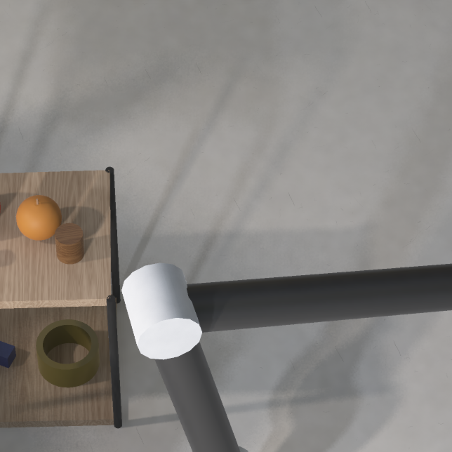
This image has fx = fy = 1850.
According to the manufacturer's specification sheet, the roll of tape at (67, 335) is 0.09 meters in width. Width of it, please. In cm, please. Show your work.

Real span ≈ 9.0 cm (as stated)
So the width is 9.0 cm.
